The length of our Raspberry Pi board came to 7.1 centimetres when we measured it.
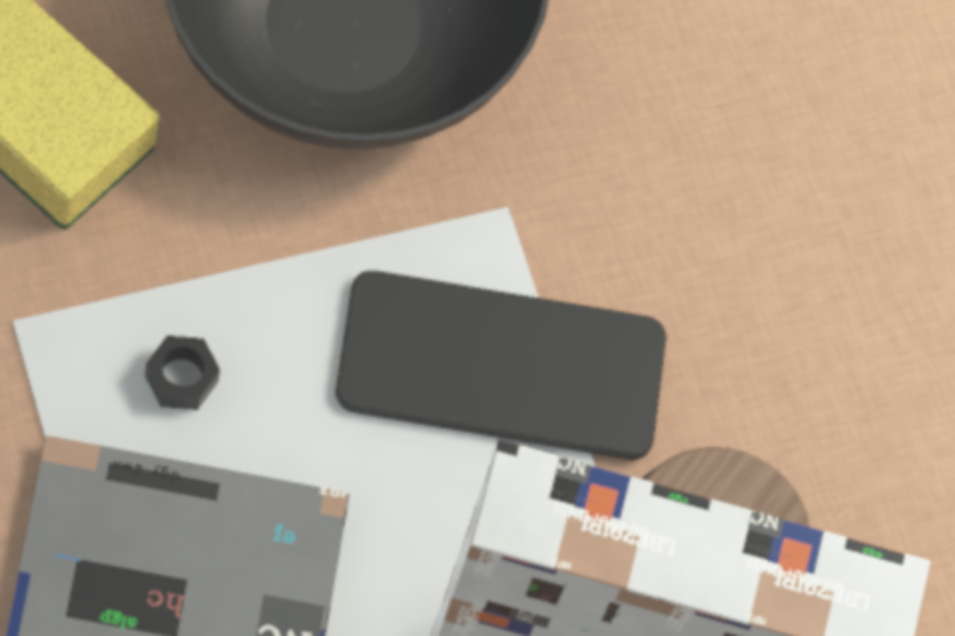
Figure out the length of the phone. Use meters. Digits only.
0.16
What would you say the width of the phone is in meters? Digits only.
0.07
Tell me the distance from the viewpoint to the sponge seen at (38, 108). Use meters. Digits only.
2.17
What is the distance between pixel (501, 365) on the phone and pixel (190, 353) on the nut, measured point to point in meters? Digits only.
0.15
